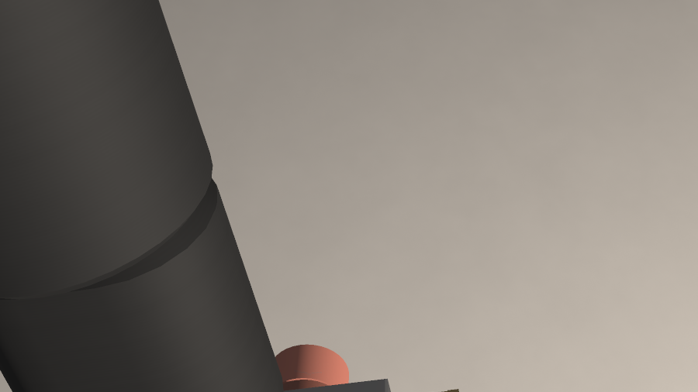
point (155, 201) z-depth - 163 mm
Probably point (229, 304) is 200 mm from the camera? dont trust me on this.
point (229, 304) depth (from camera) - 186 mm
